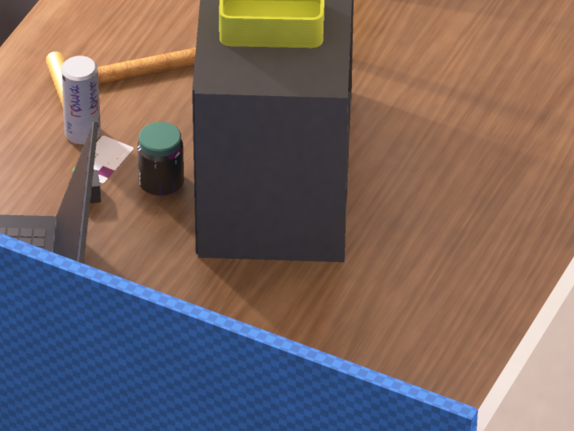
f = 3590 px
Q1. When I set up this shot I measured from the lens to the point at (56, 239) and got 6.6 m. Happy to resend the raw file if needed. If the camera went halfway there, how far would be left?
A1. 3.3 m

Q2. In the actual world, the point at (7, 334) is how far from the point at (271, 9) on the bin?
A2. 0.83 m

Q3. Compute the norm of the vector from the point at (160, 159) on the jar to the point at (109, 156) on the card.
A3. 0.18 m

